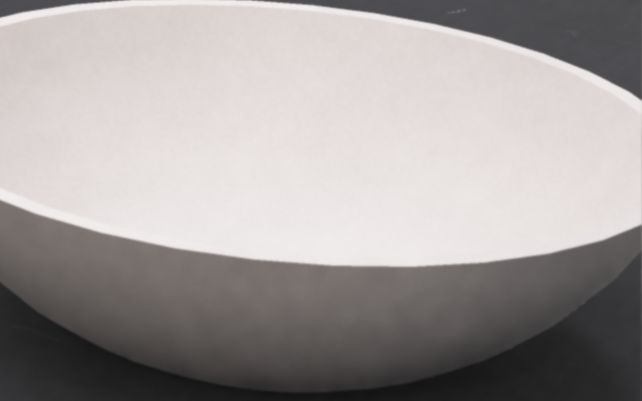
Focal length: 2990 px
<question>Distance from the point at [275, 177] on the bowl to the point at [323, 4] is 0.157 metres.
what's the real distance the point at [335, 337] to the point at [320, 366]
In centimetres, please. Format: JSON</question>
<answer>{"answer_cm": 1.1}</answer>
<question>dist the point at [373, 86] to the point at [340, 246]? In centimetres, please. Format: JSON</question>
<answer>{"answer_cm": 3.8}</answer>
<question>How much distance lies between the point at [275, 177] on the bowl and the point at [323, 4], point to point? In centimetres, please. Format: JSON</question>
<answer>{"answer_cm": 15.7}</answer>
